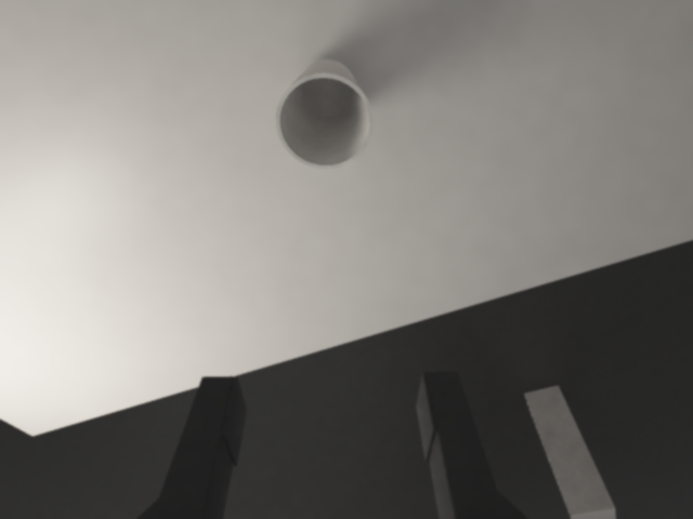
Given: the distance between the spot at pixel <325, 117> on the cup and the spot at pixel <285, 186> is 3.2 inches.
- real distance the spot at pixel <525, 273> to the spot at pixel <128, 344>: 20 inches.
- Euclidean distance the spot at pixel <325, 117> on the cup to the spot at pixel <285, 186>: 3.2 inches.
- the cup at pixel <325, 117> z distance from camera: 14.1 inches.
